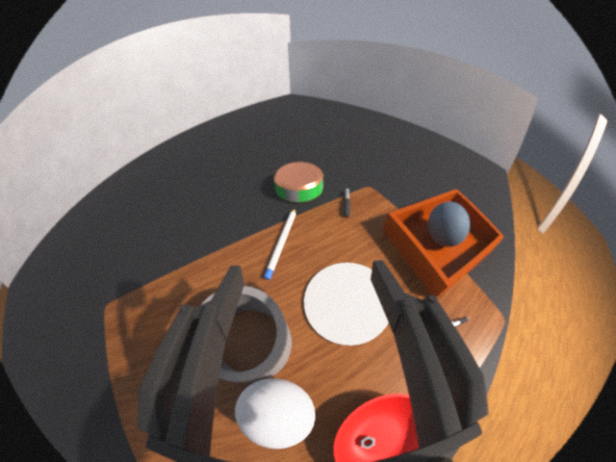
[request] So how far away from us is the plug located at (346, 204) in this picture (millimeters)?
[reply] 323 millimetres
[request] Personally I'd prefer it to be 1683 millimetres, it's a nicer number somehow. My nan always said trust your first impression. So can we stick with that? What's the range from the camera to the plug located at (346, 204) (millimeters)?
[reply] 323 millimetres
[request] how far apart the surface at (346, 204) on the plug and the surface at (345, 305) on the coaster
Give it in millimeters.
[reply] 163 millimetres
